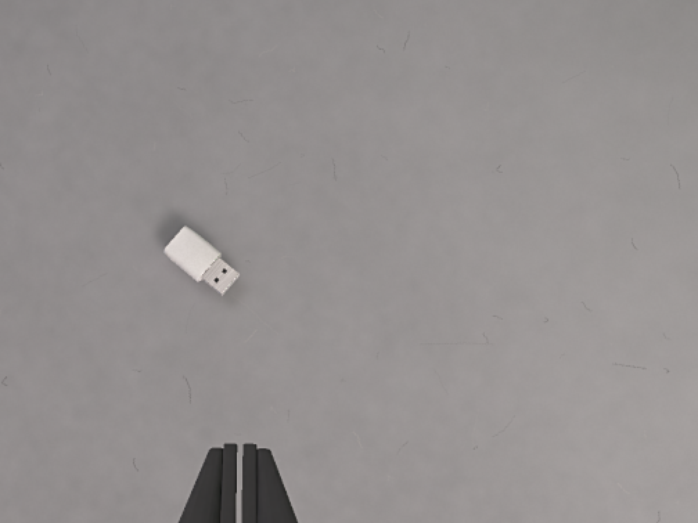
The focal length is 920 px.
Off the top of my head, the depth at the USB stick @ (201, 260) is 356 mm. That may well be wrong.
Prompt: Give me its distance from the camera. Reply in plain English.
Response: 399 mm from the camera.

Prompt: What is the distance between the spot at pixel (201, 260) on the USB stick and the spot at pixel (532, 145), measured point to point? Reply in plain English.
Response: I get 160 mm.

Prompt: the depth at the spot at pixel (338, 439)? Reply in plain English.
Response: Its depth is about 393 mm.

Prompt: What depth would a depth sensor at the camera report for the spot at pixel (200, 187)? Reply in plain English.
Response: About 415 mm.

